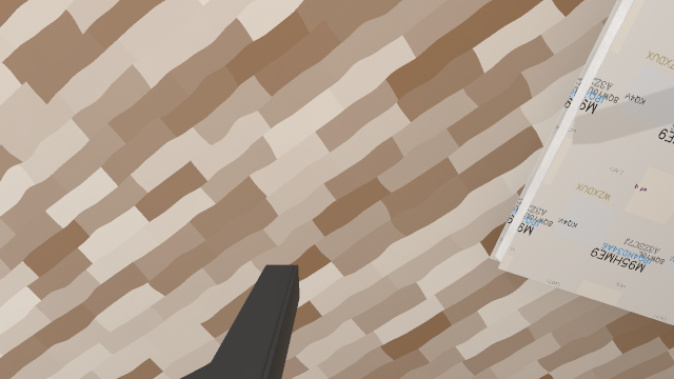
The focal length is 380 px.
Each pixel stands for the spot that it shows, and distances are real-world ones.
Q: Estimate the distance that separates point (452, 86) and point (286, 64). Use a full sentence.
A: The 3D distance between point (452, 86) and point (286, 64) comes to 6.8 cm.
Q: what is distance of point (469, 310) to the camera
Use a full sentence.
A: The camera sees point (469, 310) at a depth of 18.6 cm.
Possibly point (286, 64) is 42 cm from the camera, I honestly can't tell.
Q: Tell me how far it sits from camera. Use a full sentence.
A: Seen from the camera, point (286, 64) lies at a depth of 15.5 cm.
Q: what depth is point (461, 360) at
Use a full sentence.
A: The depth of point (461, 360) is 19.4 cm.
